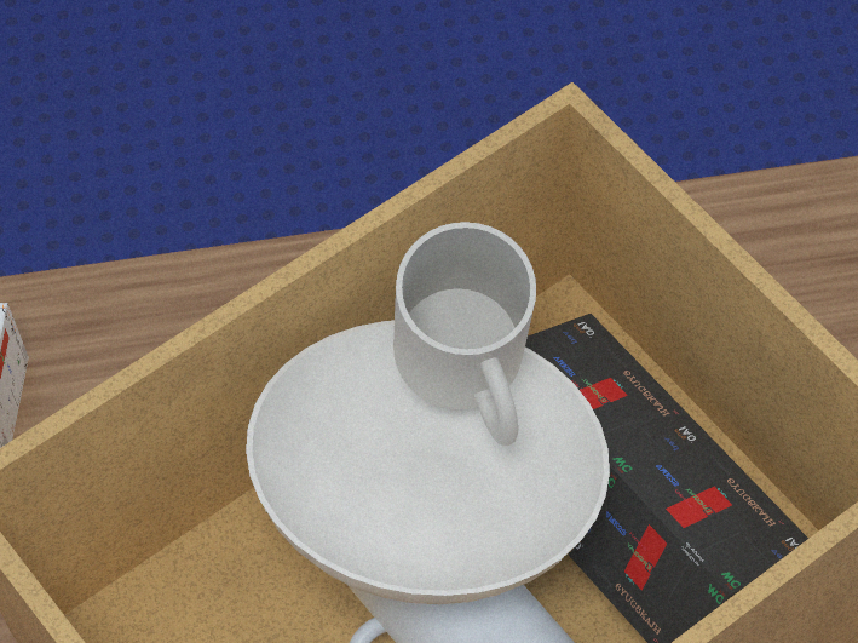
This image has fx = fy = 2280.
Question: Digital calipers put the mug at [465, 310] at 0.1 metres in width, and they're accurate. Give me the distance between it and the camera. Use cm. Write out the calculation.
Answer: True size ≈ 10.0 cm (your figure)
Opposite edges: (394, 321), (525, 339)
Size in pixels = √((525 − 394)² + (339 − 321)²) = 132 px
Distance from the camera = focal length × true size ÷ size in pixels = 2280 × 10.0 ÷ 132 = 172.7 cm
